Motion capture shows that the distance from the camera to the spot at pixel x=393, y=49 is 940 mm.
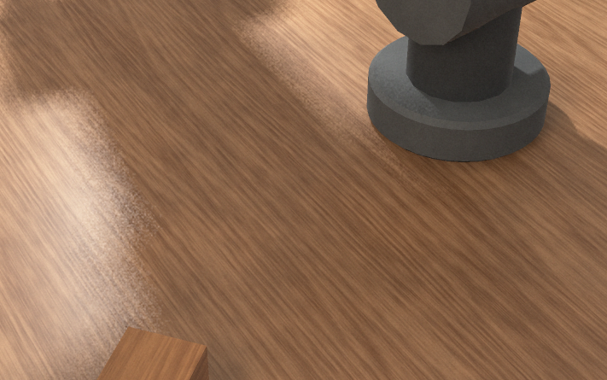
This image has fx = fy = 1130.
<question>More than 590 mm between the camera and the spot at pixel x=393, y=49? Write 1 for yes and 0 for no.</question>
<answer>1</answer>
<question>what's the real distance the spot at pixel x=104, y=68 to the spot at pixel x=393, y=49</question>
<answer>255 mm</answer>
